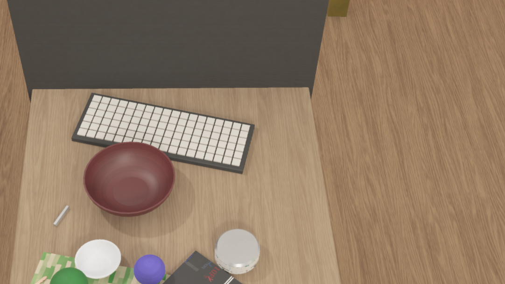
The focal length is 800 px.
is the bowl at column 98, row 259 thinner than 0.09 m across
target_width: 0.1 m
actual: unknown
yes
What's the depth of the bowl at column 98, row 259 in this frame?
1.49 m
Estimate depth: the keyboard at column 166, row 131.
1.68 m
